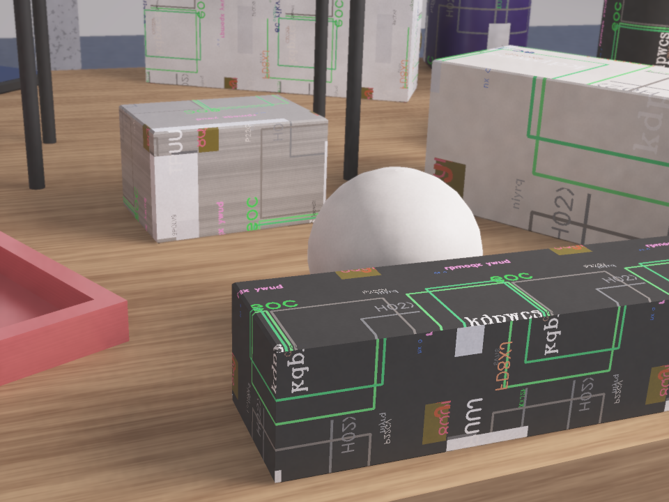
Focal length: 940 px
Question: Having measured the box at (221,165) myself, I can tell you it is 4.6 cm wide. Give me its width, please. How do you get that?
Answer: Real size = 4.6 cm (your figure)
So the width is 4.6 cm.
